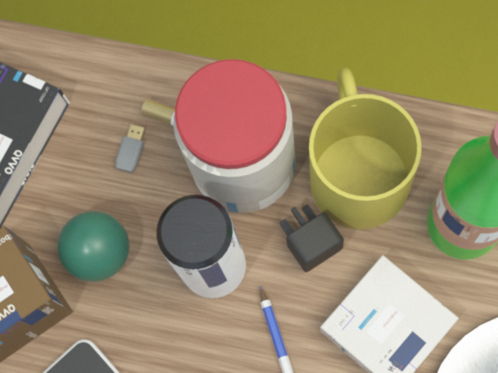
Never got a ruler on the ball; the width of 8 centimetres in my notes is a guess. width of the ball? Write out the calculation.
Depth ≈ 77.0 cm
Endpoints: (57, 246), (128, 246)
Apparent size = 128 - 57 = 71 px
Focal length ≈ 990 px
Actual size = depth * apparent size / focal length = 77.0 * 71 / 990 = 5.5 cm
